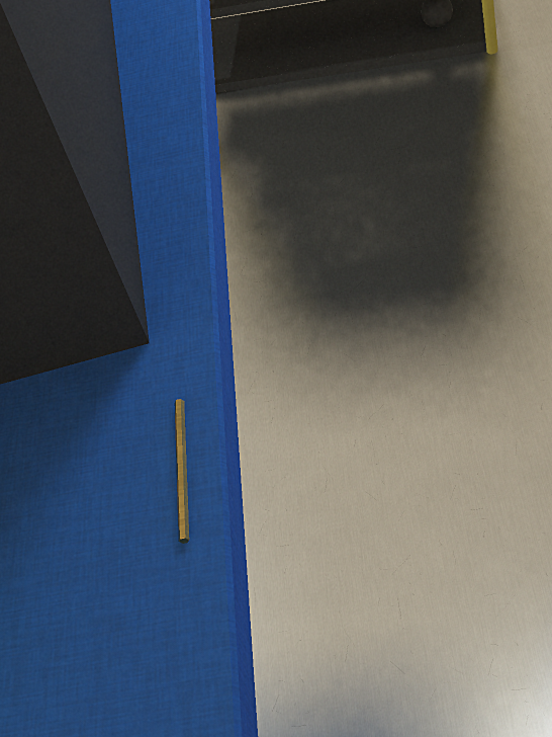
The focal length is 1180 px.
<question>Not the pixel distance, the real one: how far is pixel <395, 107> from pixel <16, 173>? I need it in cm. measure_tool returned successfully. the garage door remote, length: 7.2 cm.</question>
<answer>My estimate is 174.3 cm.</answer>
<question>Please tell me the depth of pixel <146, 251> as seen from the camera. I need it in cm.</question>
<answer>54.9 cm or so.</answer>
